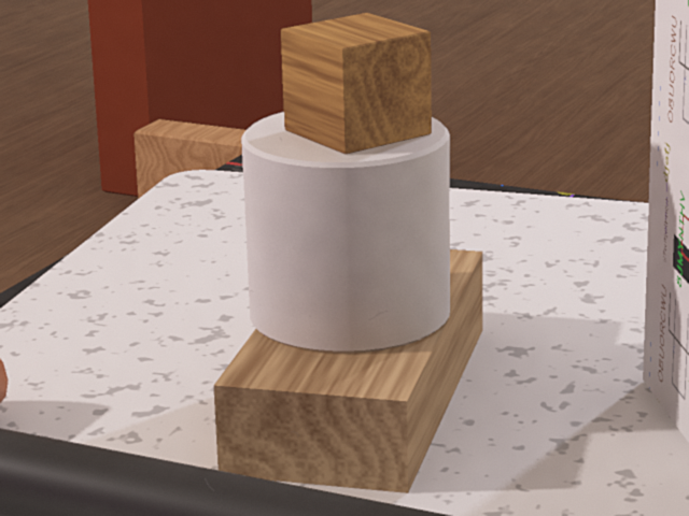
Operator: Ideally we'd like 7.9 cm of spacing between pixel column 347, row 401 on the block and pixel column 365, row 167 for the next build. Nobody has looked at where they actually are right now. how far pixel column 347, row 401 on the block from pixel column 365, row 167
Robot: 6.8 cm
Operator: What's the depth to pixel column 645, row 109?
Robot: 334 cm
